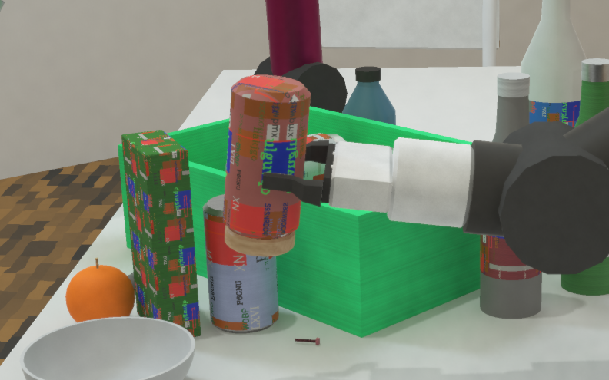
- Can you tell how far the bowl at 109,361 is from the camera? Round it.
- about 116 centimeters
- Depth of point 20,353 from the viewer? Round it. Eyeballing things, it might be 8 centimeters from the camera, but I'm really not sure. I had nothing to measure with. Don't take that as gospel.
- about 122 centimeters
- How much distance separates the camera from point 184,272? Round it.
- about 121 centimeters
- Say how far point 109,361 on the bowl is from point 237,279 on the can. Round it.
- about 14 centimeters
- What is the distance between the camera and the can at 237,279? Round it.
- about 122 centimeters
